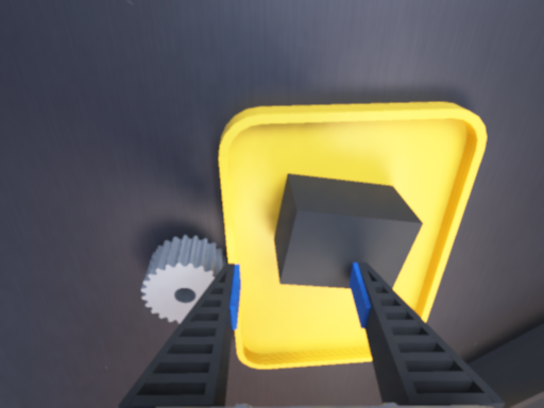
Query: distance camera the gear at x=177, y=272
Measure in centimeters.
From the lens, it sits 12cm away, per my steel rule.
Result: 12cm
